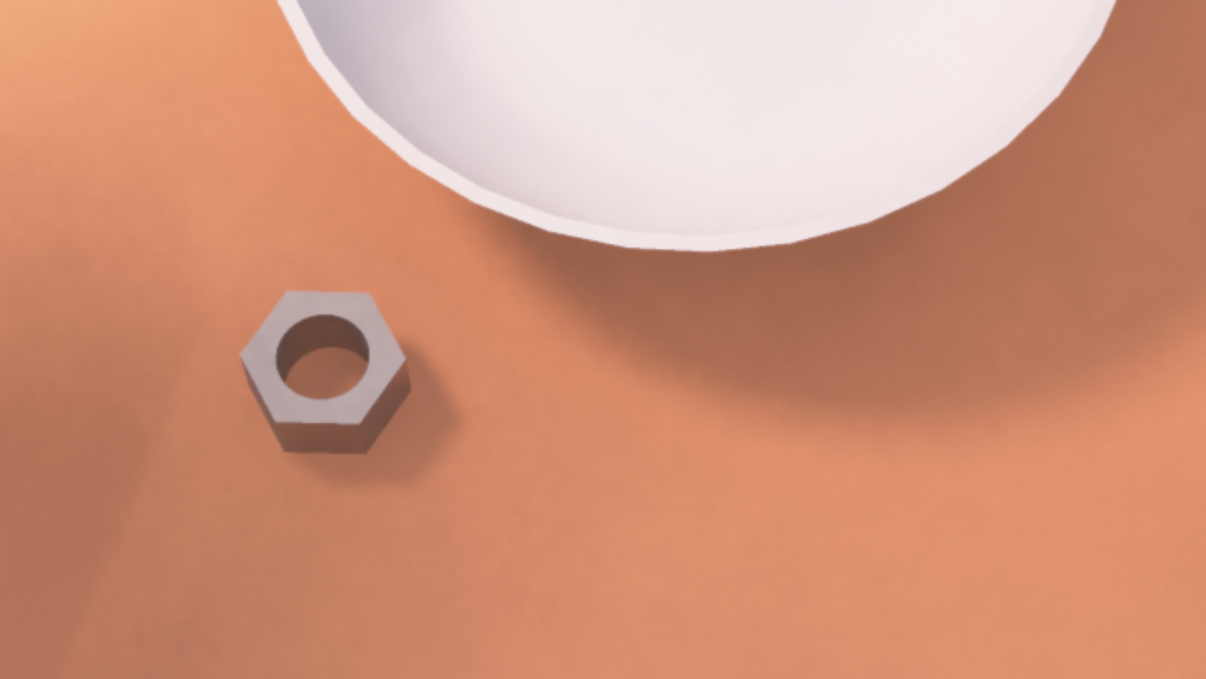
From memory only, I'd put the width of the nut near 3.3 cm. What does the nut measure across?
2.6 cm.

